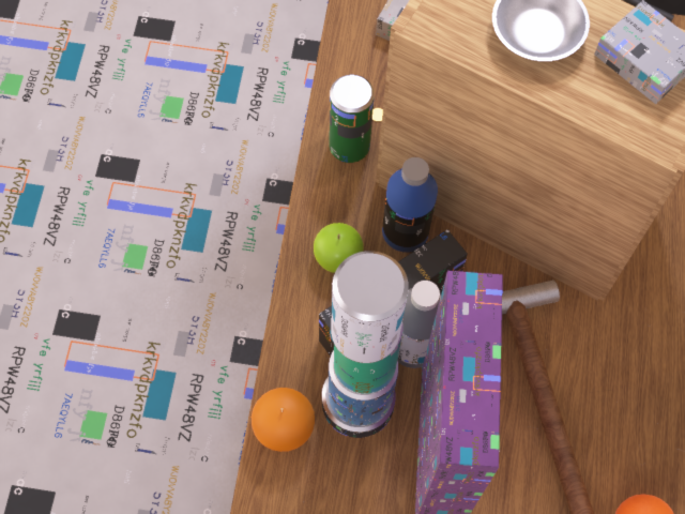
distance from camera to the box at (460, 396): 104.5 cm
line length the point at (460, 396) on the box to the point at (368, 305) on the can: 13.6 cm
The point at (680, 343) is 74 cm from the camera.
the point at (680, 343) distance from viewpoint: 74 cm
